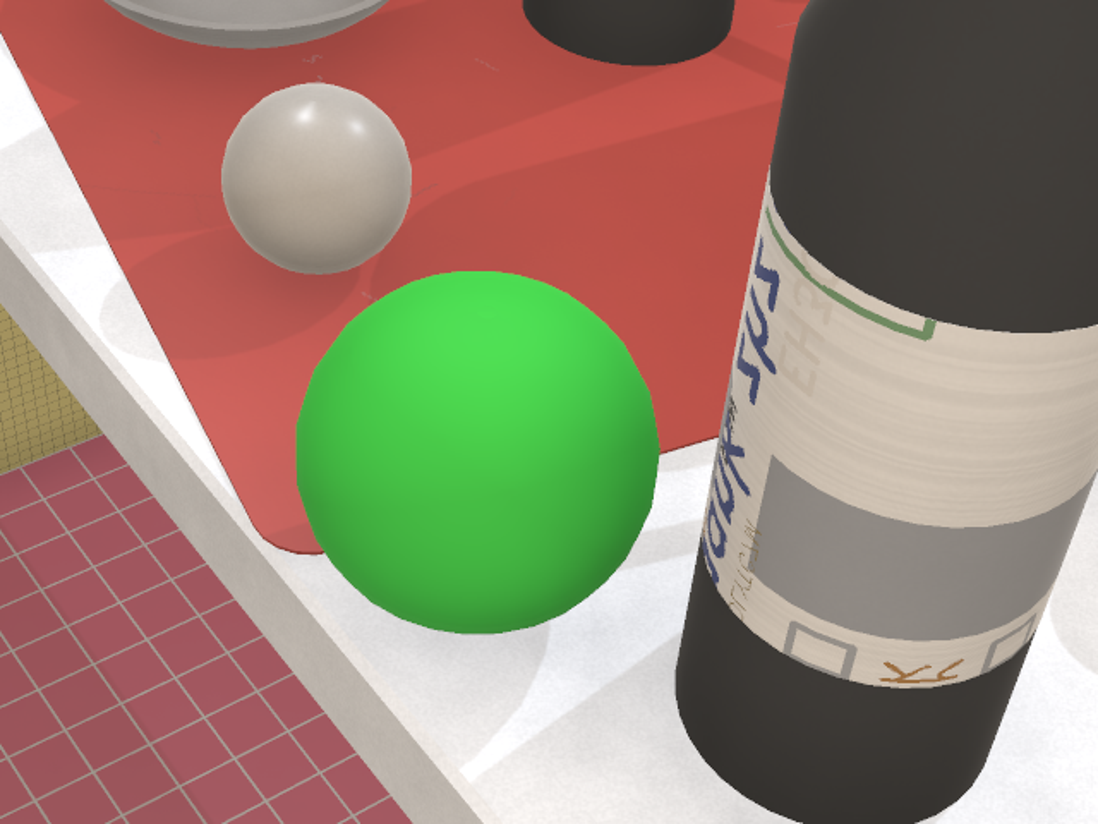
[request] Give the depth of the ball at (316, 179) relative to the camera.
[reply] 40 cm
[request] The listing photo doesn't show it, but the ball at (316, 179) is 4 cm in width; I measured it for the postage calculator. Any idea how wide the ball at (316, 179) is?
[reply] 4 cm
